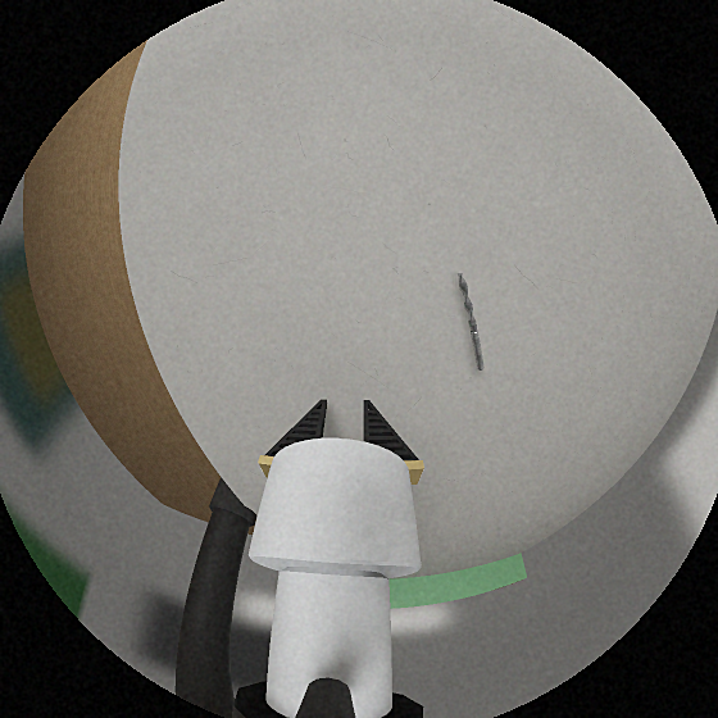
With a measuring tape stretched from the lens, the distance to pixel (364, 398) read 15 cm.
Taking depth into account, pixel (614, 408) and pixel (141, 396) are 221 cm apart.
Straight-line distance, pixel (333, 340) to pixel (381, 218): 7 cm.
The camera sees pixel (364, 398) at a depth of 15 cm.
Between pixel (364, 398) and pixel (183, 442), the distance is 204 cm.
